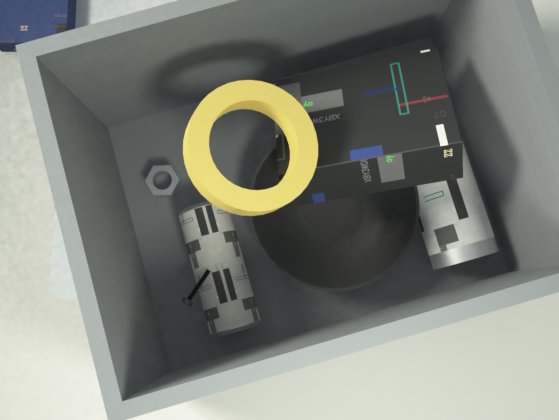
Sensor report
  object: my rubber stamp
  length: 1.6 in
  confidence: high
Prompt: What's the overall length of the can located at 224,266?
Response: Around 5.2 in.

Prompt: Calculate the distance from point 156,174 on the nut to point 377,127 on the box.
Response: Around 10.1 in.

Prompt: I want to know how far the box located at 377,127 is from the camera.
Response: Around 23.4 in.

